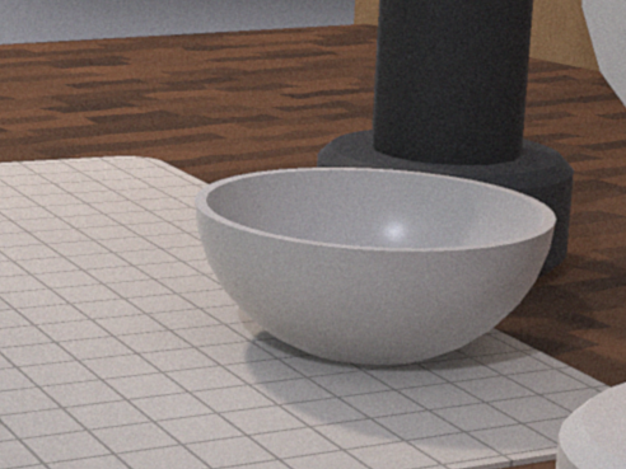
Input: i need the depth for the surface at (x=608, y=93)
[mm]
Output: I'd estimate 945 mm.
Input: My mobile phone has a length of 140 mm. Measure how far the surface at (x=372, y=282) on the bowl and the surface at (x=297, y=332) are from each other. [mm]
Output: Around 30 mm.
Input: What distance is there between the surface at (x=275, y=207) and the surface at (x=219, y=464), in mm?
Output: roughly 135 mm
